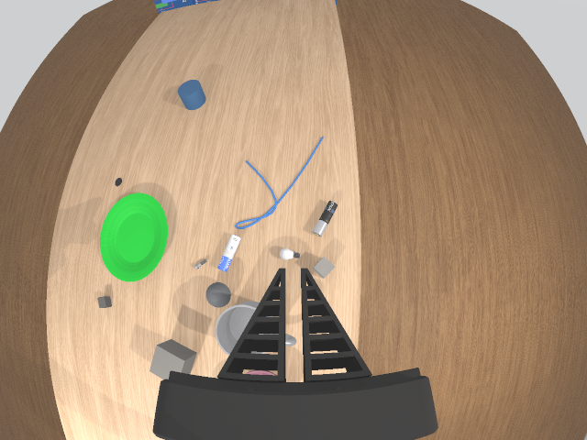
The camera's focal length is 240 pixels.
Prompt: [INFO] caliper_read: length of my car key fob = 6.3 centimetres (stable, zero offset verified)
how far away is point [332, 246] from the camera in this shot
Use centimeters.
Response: Around 42.2 centimetres

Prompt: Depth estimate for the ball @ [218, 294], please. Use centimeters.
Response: Around 35.7 centimetres

